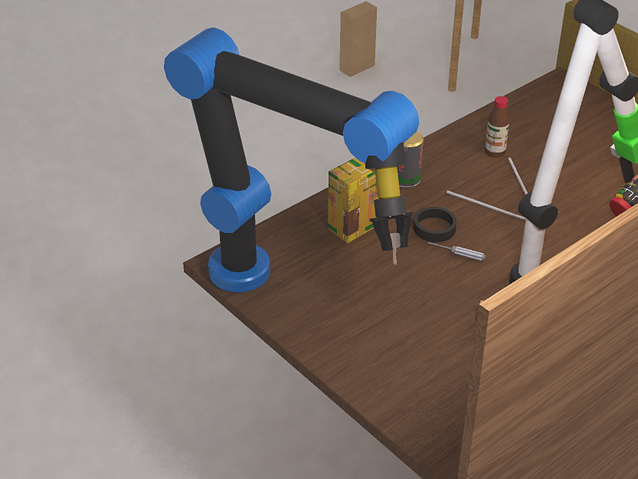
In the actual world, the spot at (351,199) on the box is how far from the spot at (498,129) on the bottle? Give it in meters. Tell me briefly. approx 0.46 m
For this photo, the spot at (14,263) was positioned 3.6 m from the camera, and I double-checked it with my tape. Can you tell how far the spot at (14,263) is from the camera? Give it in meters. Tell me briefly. From what you told me, 3.6 m.
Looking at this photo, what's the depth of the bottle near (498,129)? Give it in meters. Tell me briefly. Depth: 2.81 m.
